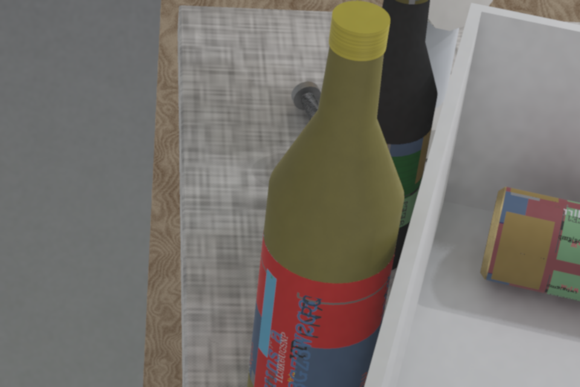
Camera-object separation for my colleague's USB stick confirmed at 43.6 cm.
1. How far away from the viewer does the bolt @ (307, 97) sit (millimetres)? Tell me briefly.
The camera is 1242 millimeters from the bolt @ (307, 97).
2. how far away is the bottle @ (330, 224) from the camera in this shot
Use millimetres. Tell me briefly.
About 860 millimeters.
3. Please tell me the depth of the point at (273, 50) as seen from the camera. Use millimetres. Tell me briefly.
Roughly 1316 millimeters from the viewpoint.
